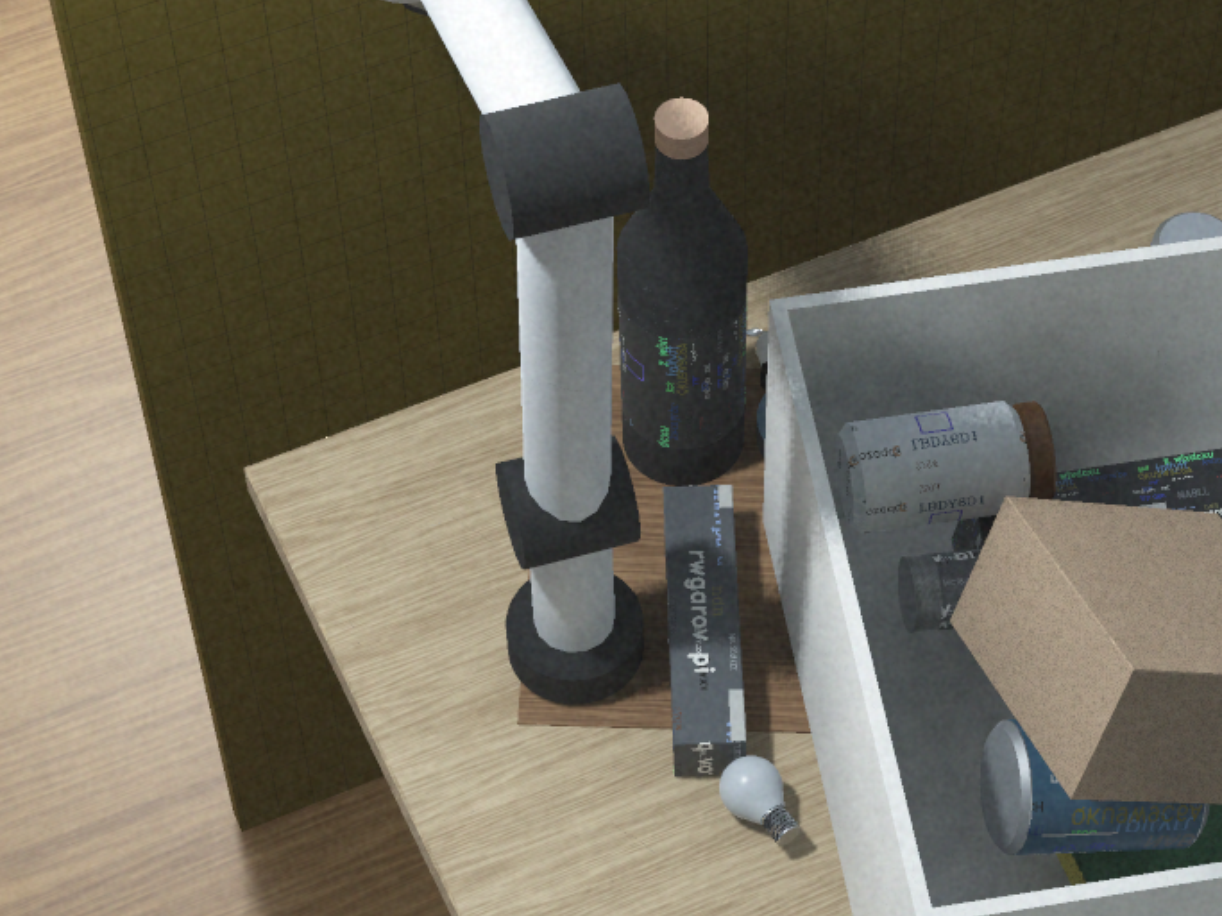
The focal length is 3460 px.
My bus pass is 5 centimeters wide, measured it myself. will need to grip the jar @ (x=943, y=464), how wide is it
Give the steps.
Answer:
Distance ≈ 194.1 cm
Opposite edges: (938, 409), (953, 519)
Size in pixels = √((953 - 938)² + (519 - 409)²) = 111 px
True size = distance · size in pixels / focal length = 194.1 · 111 / 3460 = 6.2 cm
